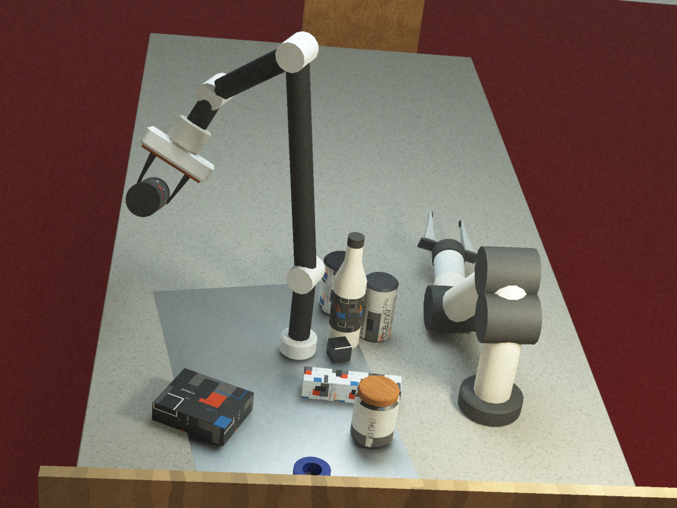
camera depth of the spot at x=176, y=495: 1.61 m
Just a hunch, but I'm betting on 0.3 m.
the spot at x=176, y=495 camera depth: 1.61 m
